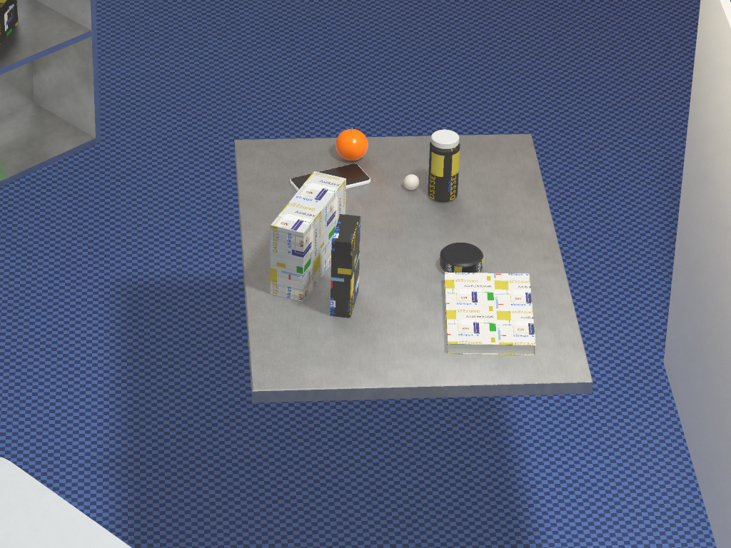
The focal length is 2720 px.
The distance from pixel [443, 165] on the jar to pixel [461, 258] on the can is 0.26 meters.
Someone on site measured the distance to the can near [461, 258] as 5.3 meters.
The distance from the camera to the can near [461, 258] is 5.3 meters.
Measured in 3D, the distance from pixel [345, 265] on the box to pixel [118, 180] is 1.74 meters.
